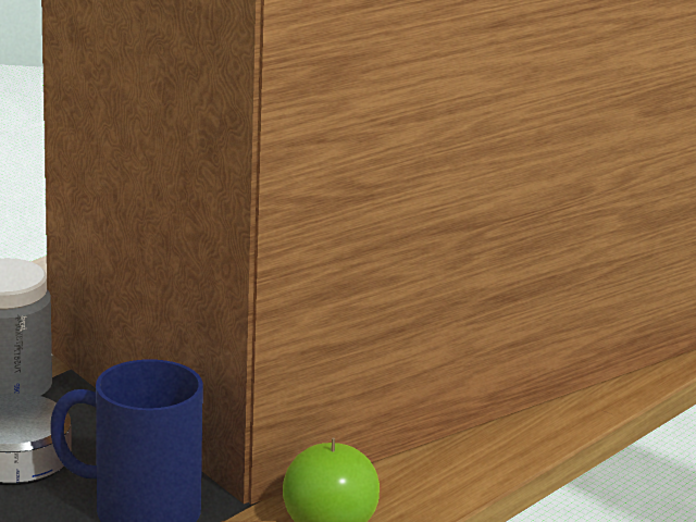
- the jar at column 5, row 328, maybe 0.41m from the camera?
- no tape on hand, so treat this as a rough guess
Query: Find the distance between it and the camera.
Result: 1.7m.
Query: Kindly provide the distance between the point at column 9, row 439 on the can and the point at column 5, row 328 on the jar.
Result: 0.11m.
